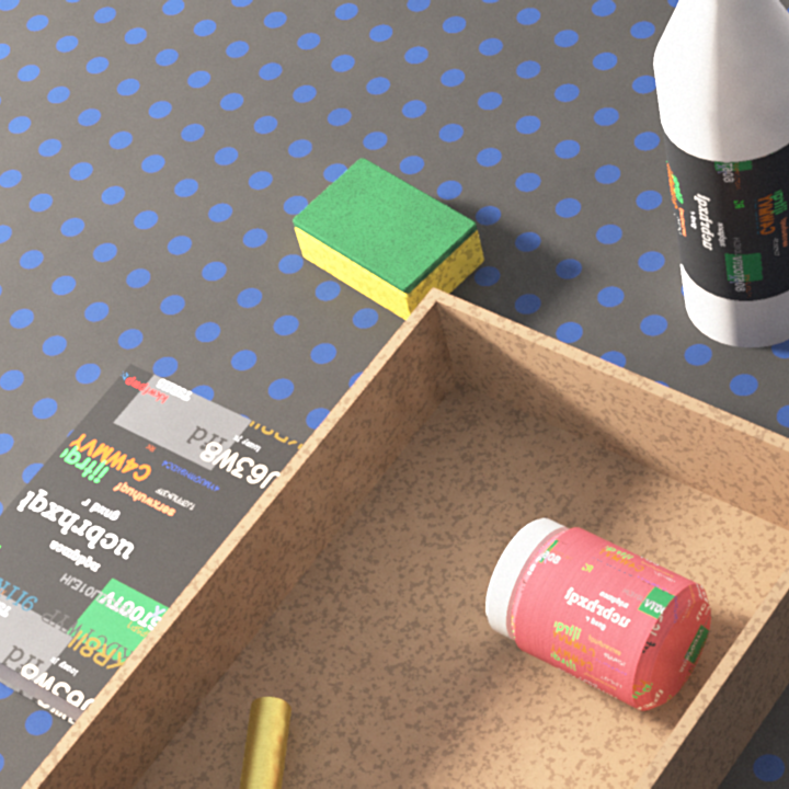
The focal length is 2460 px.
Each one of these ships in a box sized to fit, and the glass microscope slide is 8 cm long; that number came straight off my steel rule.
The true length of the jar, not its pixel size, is 11 cm.
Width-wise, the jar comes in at 7 cm.
